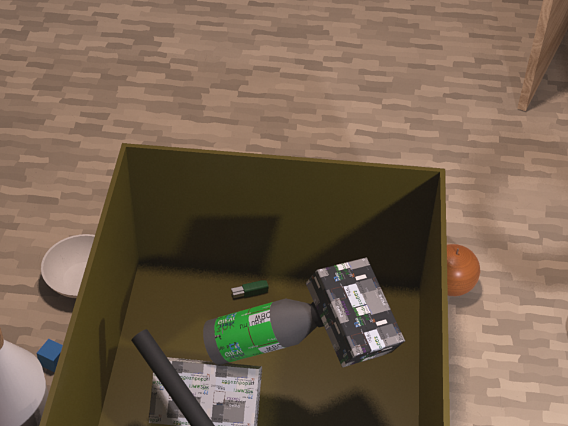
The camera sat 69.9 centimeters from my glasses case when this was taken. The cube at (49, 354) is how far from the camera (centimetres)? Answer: 132.8 centimeters
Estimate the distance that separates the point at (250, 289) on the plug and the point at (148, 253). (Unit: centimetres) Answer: 15.2 centimeters
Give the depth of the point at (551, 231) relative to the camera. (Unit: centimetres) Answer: 153.2 centimeters
